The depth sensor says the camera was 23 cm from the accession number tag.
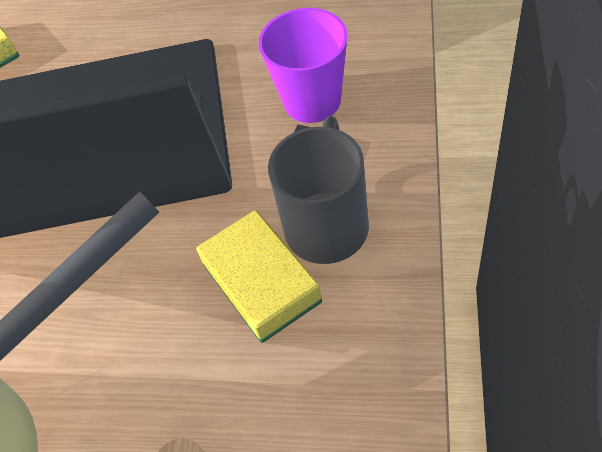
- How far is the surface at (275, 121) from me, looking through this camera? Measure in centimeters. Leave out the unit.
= 74
